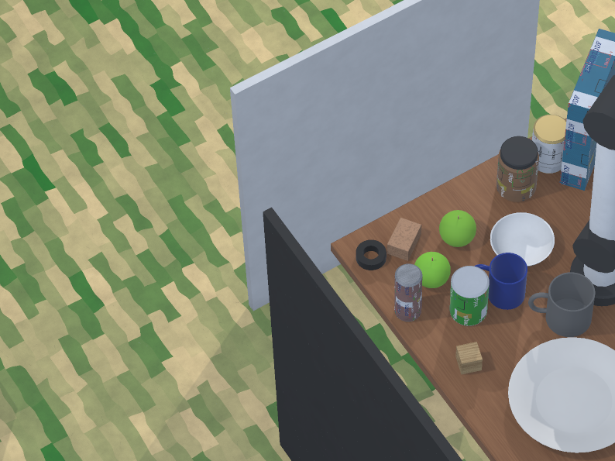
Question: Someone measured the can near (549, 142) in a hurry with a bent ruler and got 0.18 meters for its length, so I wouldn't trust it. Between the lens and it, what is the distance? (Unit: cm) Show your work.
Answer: True size ≈ 12.1 cm
Endpoints: (544, 172), (550, 115)
Size in pixels = sqrt((550 - 544)^2 + (172 - 115)^2) = 57 px
Focal length ≈ 2360 px
Depth = focal length * true size / size in pixels = 2360 * 12.1 / 57 = 501.0 cm
